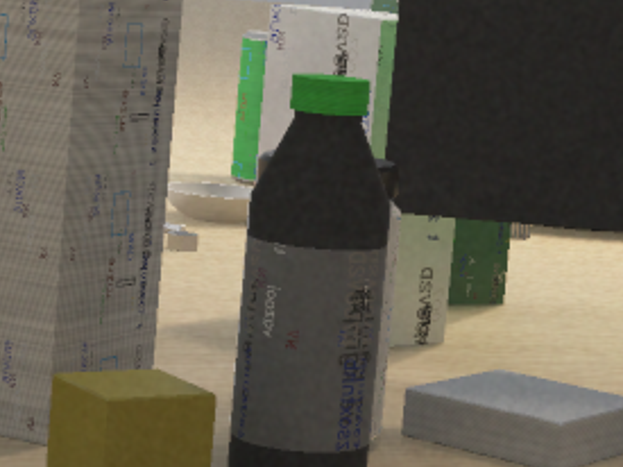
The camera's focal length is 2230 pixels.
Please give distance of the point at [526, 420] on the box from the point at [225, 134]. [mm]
1308 mm
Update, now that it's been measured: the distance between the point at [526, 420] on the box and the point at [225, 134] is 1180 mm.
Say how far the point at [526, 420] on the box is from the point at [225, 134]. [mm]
1180 mm
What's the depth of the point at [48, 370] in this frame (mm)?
795 mm
